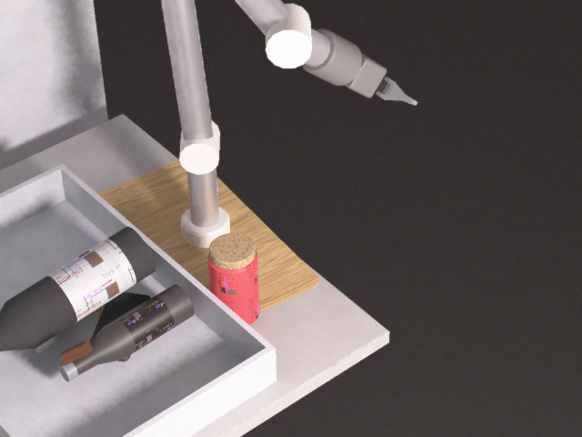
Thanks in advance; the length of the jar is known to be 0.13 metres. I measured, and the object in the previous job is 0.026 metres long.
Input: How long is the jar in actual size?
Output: 0.13 metres
